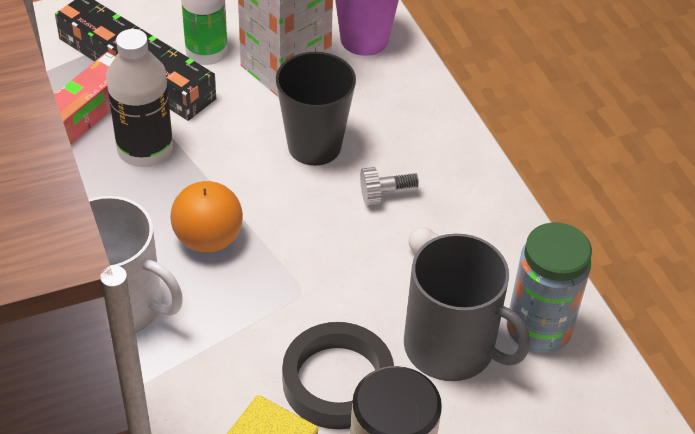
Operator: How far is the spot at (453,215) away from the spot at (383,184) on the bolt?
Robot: 0.08 meters
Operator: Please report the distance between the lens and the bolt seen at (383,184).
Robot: 1.338 meters
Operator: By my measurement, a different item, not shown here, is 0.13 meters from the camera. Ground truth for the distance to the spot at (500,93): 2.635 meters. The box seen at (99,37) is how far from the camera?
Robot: 1.447 meters
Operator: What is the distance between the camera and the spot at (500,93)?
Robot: 2.635 meters
